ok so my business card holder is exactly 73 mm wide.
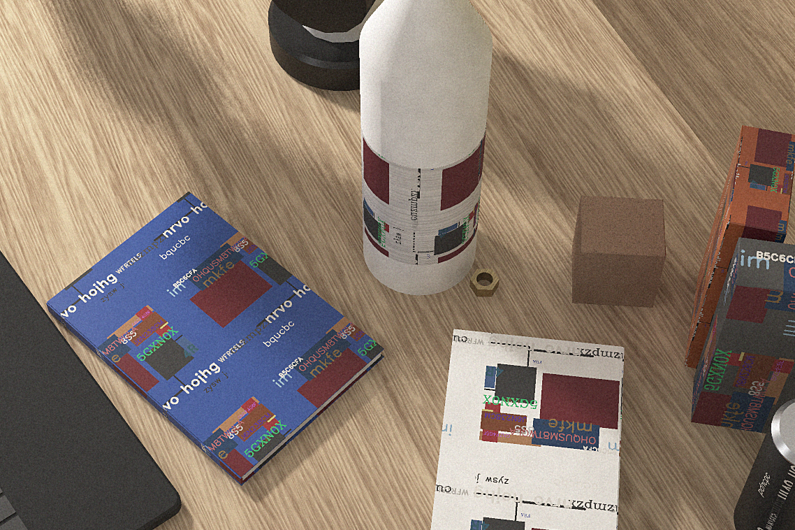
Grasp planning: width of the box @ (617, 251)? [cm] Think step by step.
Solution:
Distance ~ 111.5 cm
Edges: (572, 249), (665, 254)
Size in the image = sqrt((665 - 572)**2 + (254 - 249)**2) = 93 px
Focal length ~ 1520 px
Real size = distance * size in the image / focal length = 111.5 * 93 / 1520 = 6.8 cm
